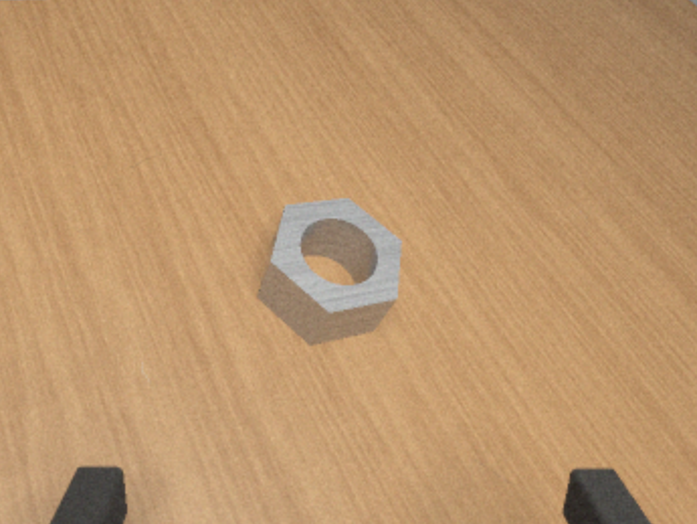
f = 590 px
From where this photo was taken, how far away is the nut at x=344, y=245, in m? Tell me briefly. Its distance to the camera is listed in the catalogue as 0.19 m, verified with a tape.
I'll go with the given 0.19 m.
